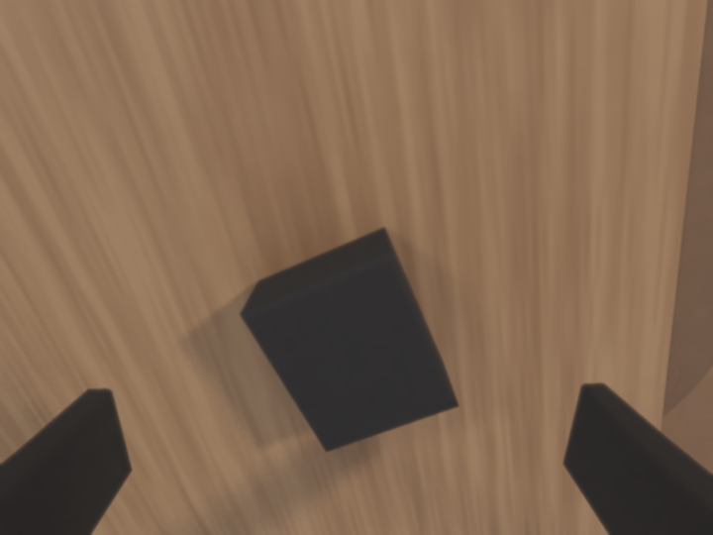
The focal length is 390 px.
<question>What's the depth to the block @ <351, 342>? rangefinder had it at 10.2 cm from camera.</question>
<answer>10.2 cm</answer>
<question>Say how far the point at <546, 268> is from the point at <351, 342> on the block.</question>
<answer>6.5 cm</answer>
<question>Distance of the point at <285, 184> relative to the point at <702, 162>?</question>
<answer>11.8 cm</answer>
